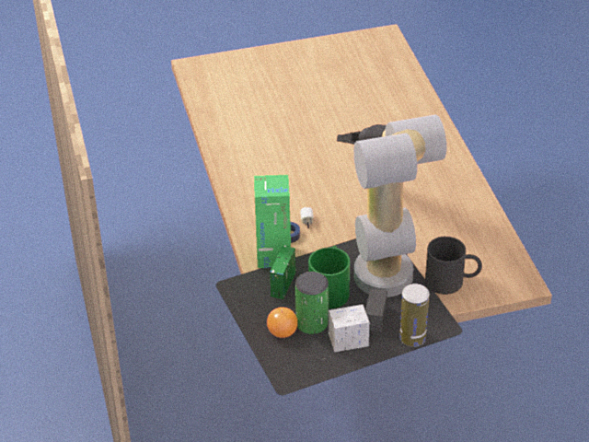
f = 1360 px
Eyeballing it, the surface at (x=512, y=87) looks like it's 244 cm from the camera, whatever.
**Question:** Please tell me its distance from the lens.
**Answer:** 447 cm

